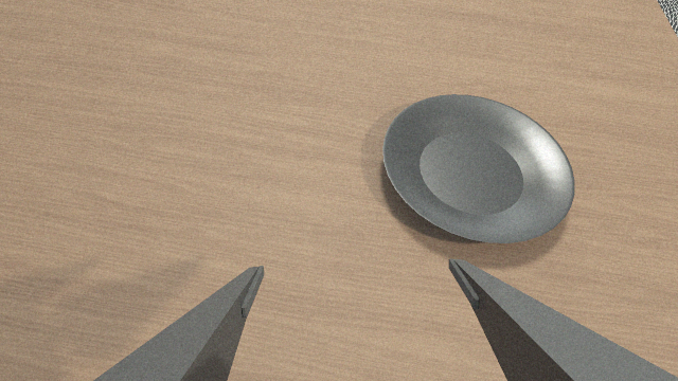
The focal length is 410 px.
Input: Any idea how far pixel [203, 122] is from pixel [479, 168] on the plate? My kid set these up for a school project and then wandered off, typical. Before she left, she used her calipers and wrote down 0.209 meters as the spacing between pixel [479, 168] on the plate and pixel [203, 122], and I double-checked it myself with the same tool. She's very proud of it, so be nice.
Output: In the real scene, pixel [479, 168] on the plate and pixel [203, 122] are separated by 0.209 meters, point to point.
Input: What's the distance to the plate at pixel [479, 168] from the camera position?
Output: The z-distance from the camera to the plate at pixel [479, 168] is 0.299 meters.
